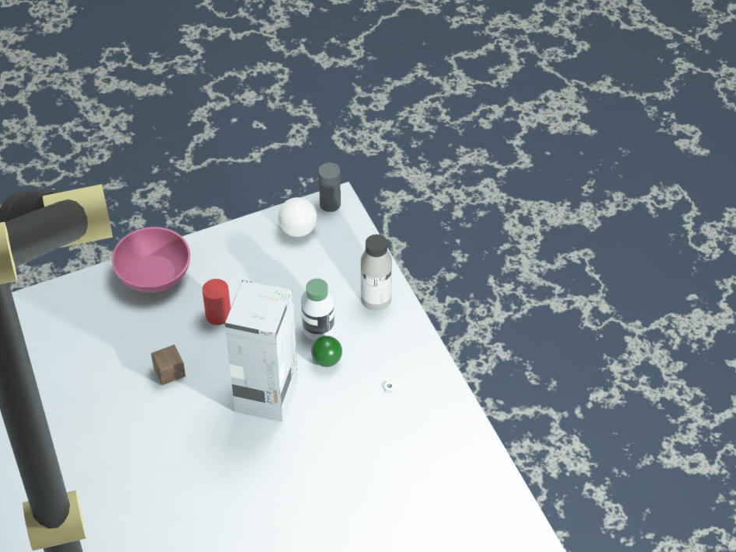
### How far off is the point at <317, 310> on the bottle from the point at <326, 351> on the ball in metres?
Around 0.06 m.

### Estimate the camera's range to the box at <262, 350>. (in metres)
About 2.08 m from the camera.

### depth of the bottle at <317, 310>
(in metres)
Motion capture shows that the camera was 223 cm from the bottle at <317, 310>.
No need to estimate: it's 2.23 m.

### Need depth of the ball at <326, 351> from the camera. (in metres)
The depth is 2.22 m.

